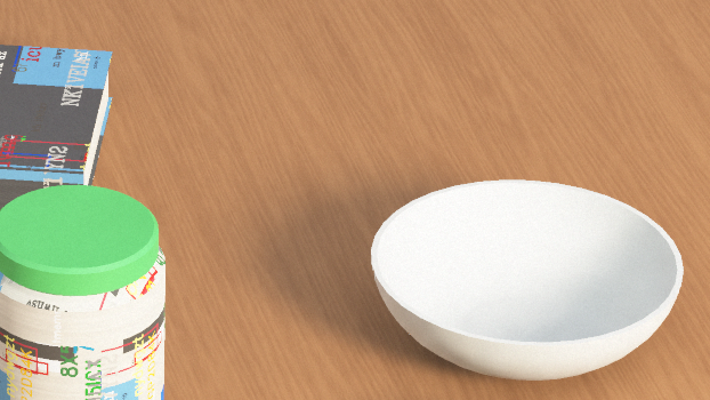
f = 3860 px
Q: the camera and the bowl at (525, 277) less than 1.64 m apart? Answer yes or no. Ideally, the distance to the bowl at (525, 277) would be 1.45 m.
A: No
